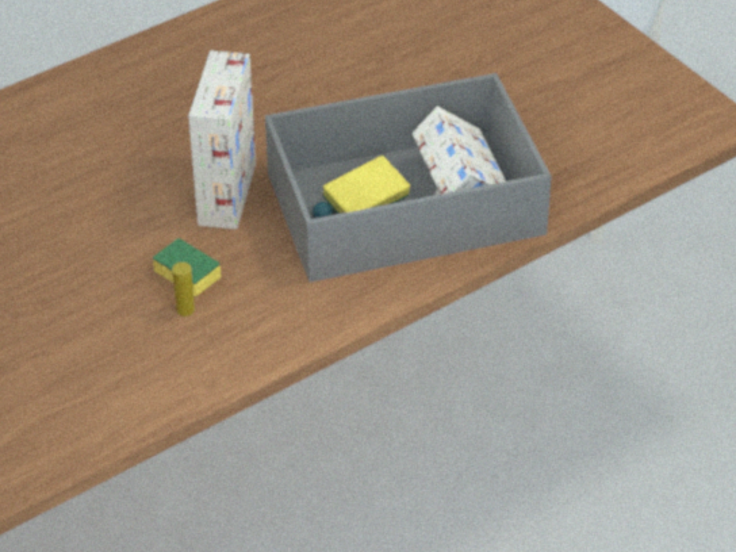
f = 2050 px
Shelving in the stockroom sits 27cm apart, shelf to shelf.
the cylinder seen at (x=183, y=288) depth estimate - 300cm
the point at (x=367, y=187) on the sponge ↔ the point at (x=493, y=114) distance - 27cm
